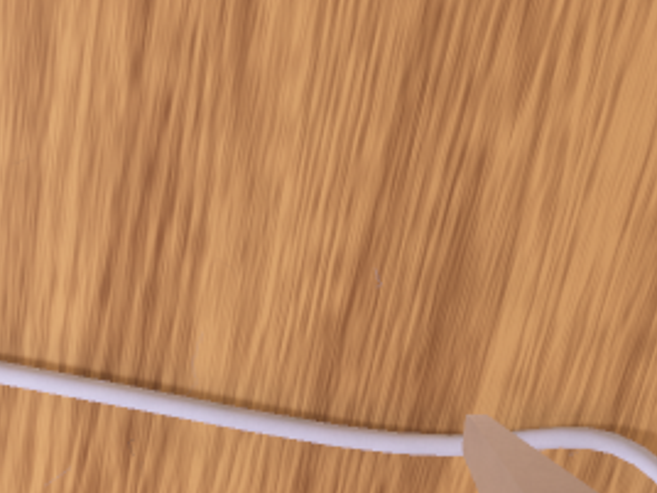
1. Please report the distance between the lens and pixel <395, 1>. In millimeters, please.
It's about 181 millimetres away.
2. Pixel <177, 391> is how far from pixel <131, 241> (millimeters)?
That's roughly 40 millimetres.
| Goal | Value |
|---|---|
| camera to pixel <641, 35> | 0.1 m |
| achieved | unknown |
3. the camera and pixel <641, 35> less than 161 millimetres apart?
no
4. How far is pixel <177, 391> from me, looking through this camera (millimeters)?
I'd estimate 197 millimetres.
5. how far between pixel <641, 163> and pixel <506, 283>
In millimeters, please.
I get 41 millimetres.
